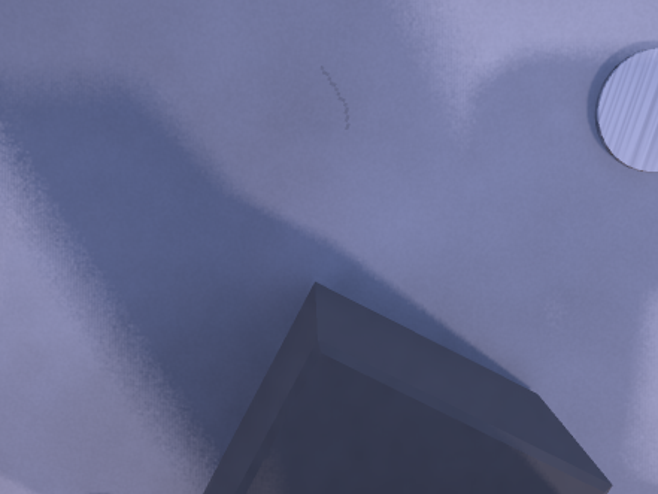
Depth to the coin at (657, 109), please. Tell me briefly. Estimated at 16.4 cm.
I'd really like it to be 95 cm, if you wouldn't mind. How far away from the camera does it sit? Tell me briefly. Roughly 16.4 cm.
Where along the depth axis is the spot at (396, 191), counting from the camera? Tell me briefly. Approximately 16.8 cm.
